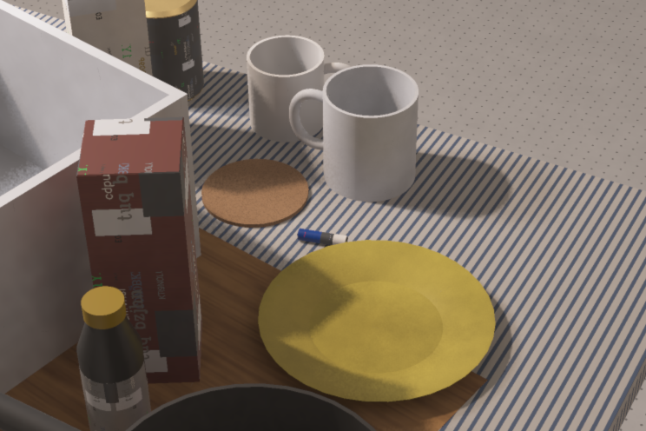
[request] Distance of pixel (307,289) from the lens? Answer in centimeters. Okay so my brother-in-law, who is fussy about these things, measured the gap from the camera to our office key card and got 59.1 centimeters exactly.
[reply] 115.9 centimeters.
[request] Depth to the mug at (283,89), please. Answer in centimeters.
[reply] 130.4 centimeters.
